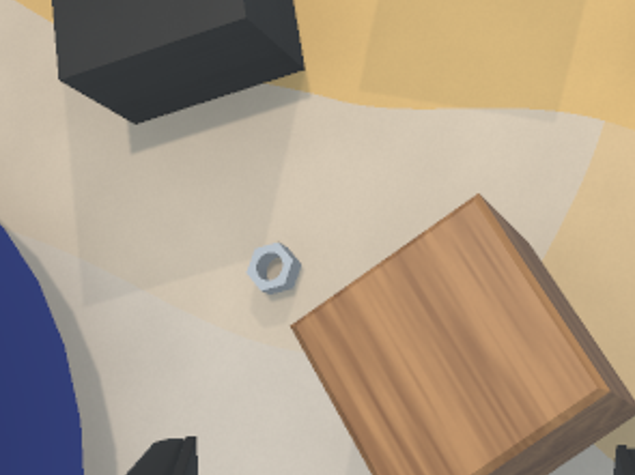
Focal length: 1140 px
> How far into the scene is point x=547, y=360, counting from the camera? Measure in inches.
7.3
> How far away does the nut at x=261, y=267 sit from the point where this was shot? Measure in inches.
10
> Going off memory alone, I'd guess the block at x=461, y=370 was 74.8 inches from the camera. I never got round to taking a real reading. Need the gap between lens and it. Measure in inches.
7.5
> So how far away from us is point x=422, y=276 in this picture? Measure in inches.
7.8
